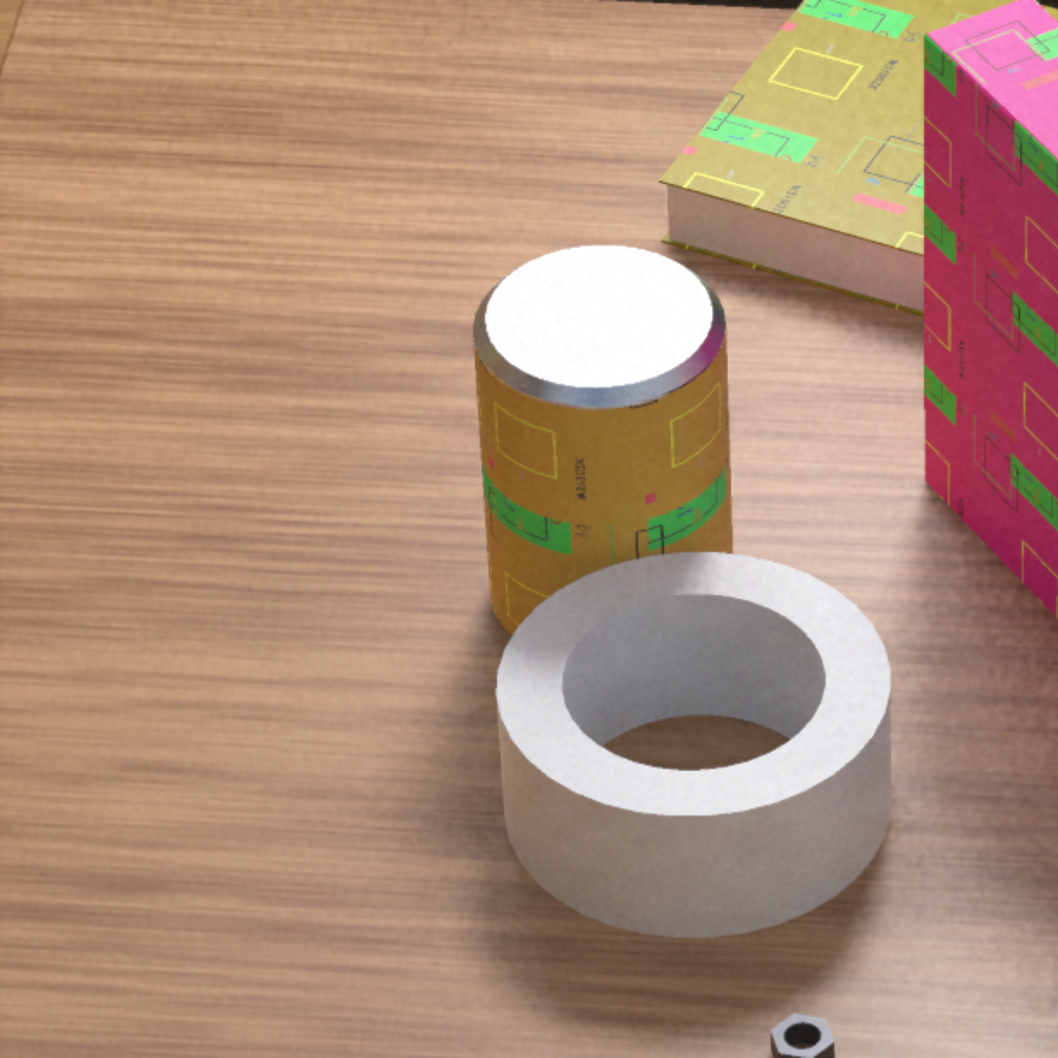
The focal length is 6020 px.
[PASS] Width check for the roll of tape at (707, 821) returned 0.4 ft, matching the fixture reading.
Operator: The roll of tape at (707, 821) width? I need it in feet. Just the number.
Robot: 0.4
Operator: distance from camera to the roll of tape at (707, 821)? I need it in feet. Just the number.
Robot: 6.1
